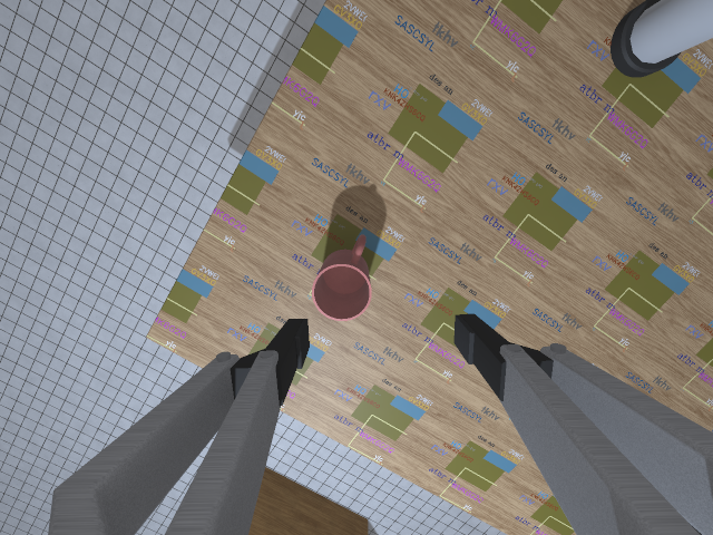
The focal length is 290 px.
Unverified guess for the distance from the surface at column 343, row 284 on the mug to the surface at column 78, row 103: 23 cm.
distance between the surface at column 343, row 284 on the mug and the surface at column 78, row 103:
123.8 cm
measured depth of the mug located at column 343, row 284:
49 cm
